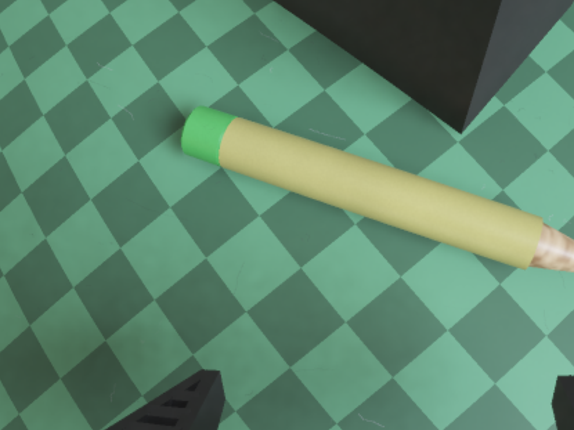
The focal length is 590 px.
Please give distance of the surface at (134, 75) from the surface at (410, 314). 13 cm
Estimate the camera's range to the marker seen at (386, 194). 16.6 cm
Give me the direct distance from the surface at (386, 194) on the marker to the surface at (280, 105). 5.4 cm
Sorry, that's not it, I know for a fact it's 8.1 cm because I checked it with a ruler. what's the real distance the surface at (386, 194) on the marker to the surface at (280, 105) 8.1 cm
